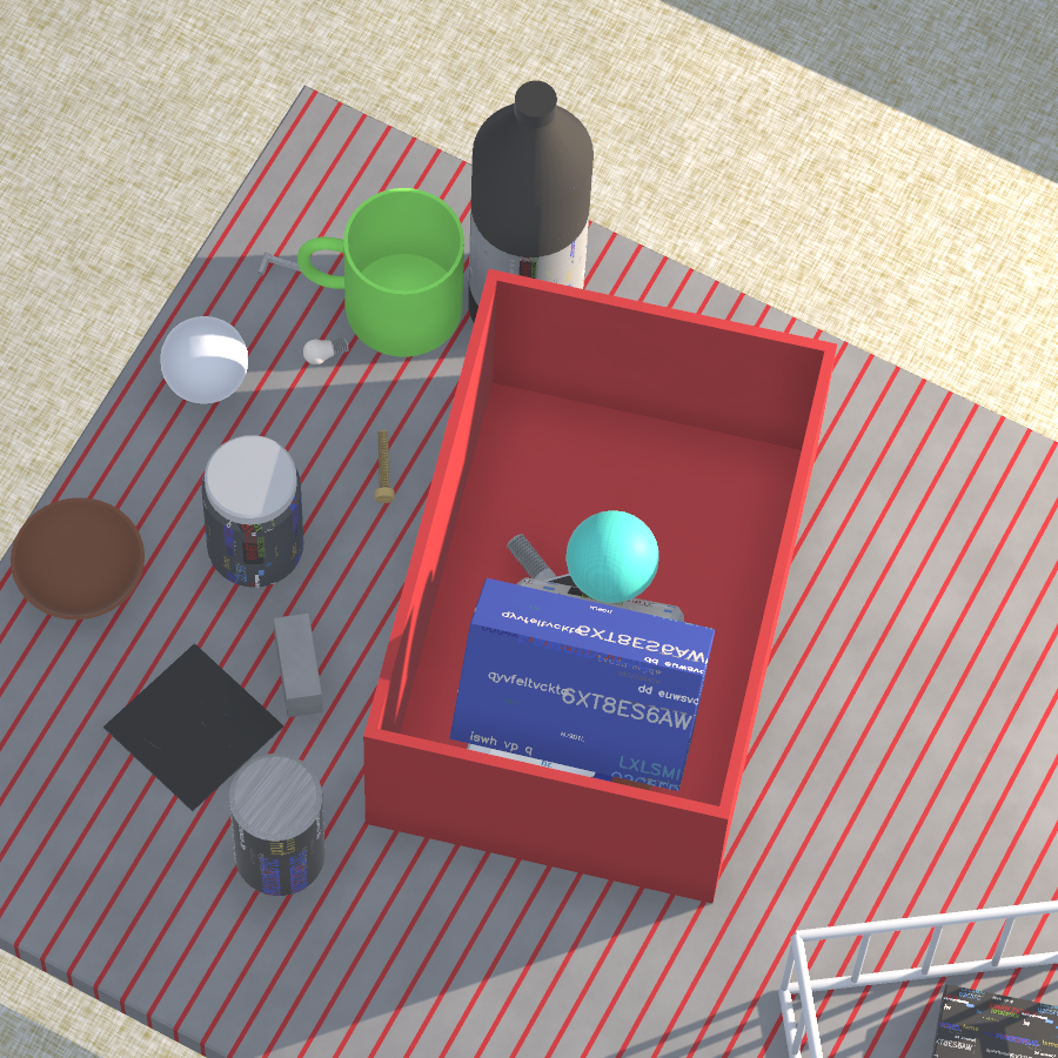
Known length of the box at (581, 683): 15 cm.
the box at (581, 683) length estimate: 15 cm
